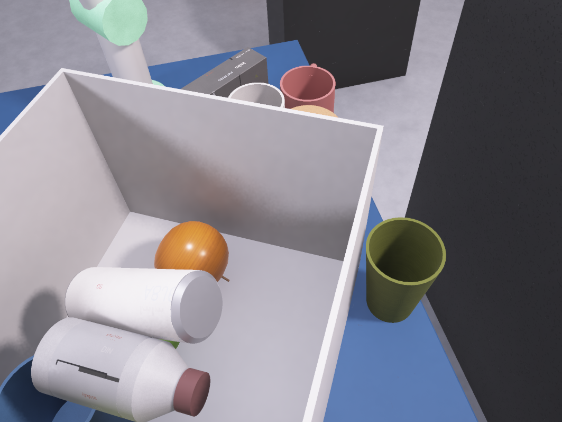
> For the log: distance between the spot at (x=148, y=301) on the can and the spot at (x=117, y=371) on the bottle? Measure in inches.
2
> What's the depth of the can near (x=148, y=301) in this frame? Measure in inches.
14
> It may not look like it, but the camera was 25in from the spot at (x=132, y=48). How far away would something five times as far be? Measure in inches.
125
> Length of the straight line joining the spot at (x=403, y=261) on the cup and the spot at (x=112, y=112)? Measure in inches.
13.2
